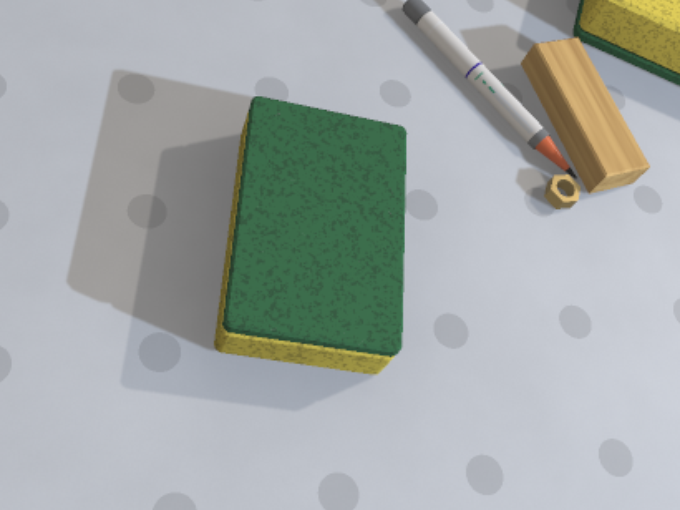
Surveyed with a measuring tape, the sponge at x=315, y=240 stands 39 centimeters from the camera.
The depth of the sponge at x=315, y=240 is 39 centimeters.
